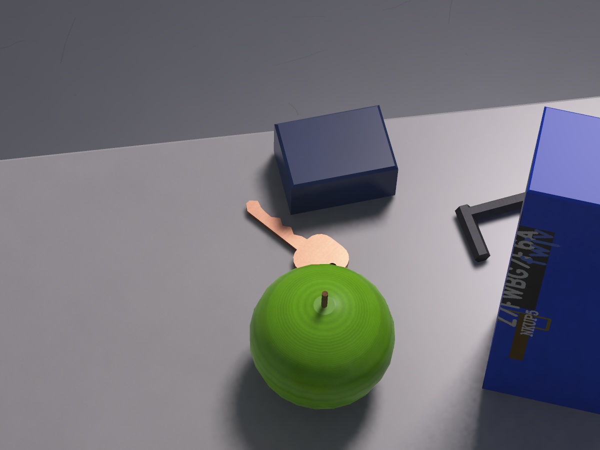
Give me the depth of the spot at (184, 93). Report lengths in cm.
The spot at (184, 93) sits about 179.6 centimeters away.

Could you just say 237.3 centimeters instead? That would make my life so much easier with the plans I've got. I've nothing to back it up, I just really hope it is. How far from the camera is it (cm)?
179.6 centimeters.

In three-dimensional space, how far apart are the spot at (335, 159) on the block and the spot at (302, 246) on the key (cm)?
Looks like 4.1 centimeters.

